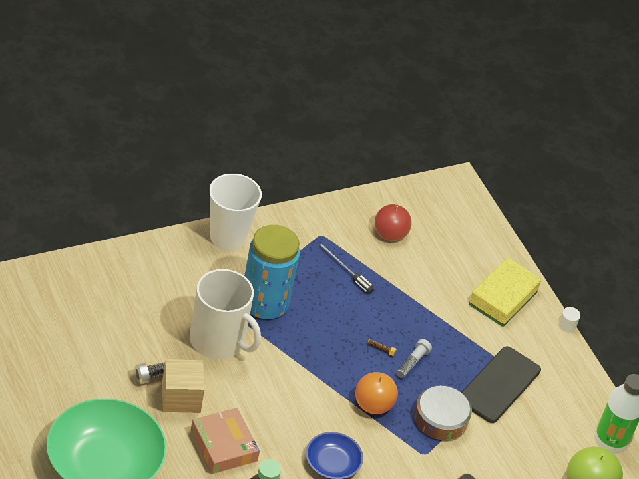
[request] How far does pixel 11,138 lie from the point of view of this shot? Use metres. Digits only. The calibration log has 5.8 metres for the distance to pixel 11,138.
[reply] 5.8
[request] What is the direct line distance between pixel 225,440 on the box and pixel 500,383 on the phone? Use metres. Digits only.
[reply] 0.61
